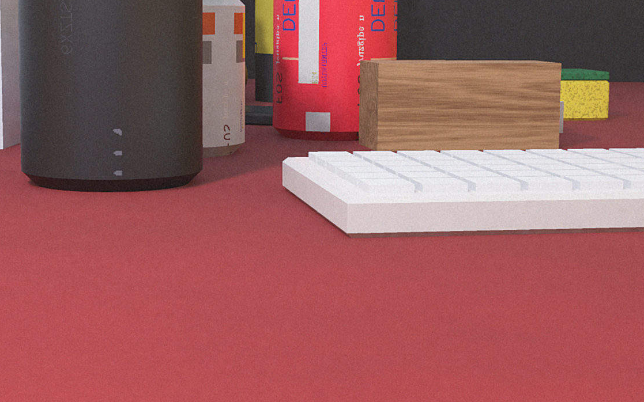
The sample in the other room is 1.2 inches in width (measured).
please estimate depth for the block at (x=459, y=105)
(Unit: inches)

30

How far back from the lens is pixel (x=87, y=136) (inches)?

22.4

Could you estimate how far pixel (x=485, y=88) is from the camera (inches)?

30.1

